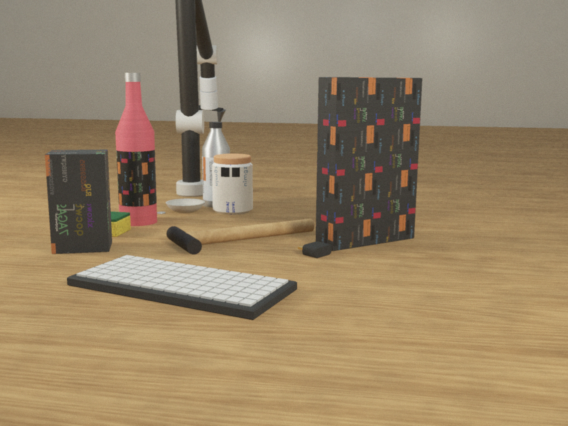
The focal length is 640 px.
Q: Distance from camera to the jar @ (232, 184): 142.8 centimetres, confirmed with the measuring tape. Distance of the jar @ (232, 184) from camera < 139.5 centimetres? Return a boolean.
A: false
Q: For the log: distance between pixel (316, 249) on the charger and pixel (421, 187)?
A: 83.4 centimetres
